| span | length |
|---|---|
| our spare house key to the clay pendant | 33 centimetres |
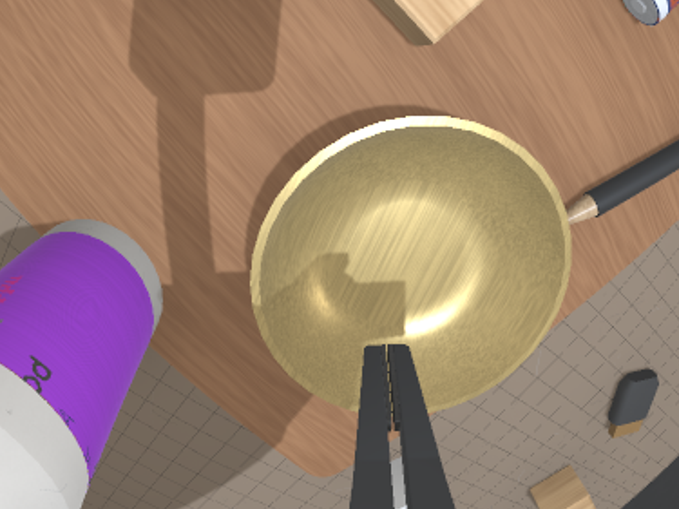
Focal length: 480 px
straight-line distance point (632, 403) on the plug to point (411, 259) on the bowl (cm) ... 16
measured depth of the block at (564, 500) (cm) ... 24
